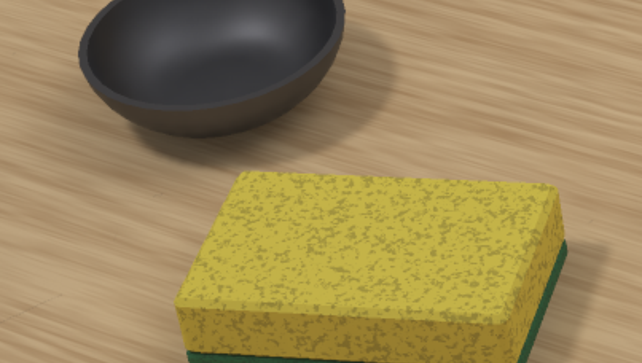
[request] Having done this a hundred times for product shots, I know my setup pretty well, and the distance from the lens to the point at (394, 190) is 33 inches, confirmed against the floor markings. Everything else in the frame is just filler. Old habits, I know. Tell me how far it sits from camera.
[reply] 33 inches
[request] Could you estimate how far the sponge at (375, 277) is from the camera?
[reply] 31.9 inches
